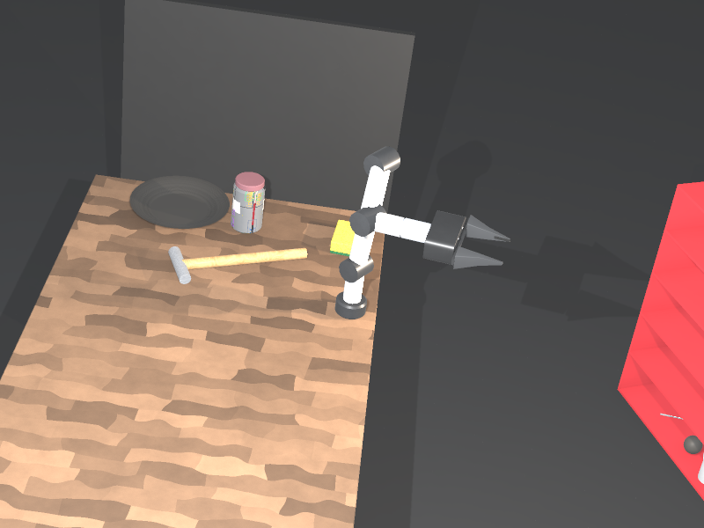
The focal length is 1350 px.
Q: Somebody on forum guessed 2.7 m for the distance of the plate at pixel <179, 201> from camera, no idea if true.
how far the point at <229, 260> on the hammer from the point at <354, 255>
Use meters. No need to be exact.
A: 0.3
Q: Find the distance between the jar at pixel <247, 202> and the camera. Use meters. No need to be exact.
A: 3.1
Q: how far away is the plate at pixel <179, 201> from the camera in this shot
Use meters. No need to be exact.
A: 3.3
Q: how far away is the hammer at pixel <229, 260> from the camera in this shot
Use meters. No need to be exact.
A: 3.1
